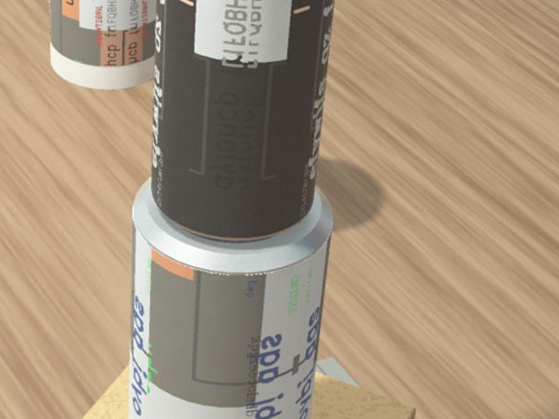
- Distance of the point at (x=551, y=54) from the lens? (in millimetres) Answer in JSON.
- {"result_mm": 949}
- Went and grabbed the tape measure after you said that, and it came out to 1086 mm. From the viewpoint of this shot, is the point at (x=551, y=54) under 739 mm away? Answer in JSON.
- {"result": false}
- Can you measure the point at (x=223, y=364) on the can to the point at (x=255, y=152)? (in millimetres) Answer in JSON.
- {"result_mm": 91}
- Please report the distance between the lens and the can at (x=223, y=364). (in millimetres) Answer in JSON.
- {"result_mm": 571}
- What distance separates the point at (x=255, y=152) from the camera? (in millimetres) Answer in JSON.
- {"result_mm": 525}
